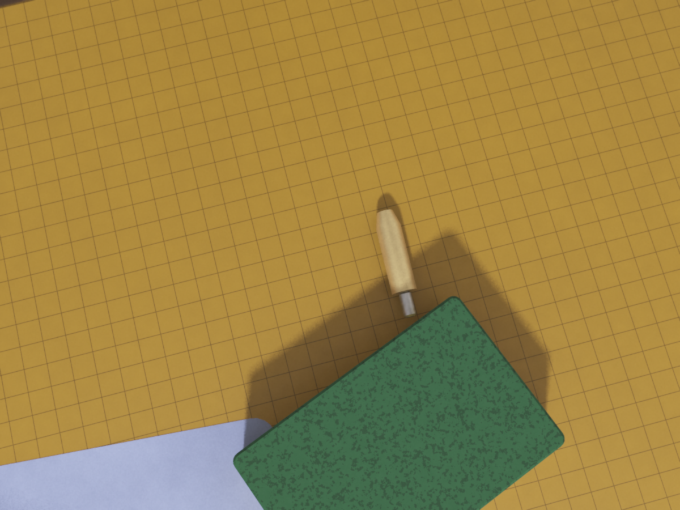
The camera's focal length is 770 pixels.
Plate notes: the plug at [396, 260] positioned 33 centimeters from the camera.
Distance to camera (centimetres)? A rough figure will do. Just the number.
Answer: 33
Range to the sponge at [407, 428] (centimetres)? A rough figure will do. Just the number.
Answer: 30
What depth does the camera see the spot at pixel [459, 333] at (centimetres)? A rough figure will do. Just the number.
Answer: 30
